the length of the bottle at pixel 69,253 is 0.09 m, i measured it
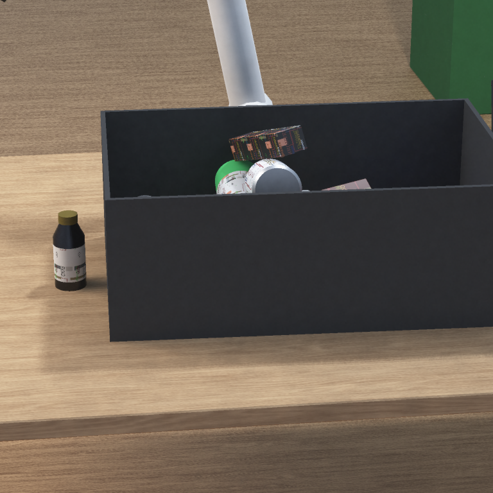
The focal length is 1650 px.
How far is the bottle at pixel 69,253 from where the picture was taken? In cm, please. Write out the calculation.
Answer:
Physical span = 9.0 cm (as stated)
Edges: (67, 210), (71, 290)
Span in pixels = sqrt((71 - 67)**2 + (290 - 210)**2) = 80 px
Depth = focal length * physical span / span in pixels = 1650 * 9.0 / 80 = 185.6 cm
